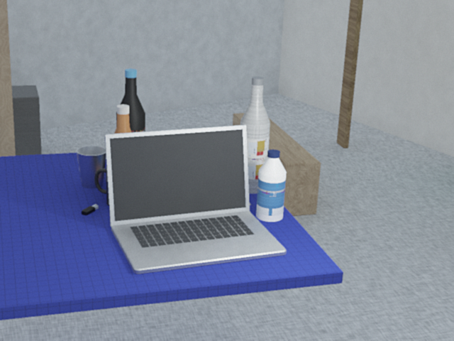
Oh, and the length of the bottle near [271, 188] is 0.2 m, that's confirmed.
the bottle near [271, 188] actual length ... 0.2 m
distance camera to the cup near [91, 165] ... 2.3 m
